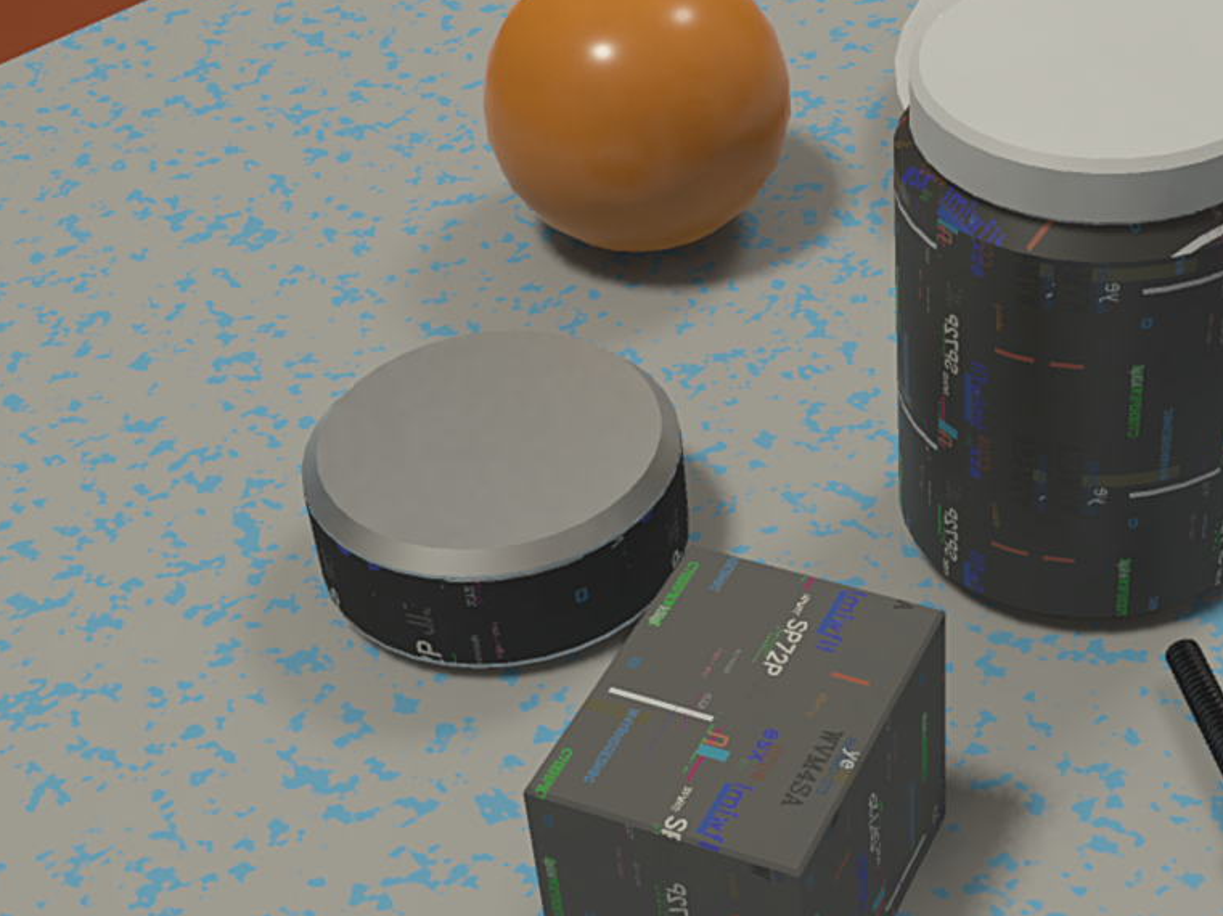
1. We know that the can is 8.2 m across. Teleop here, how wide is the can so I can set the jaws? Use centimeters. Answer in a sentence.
I think there's been a mix-up: it looks like 8.2 centimetres, not 8.2 m.
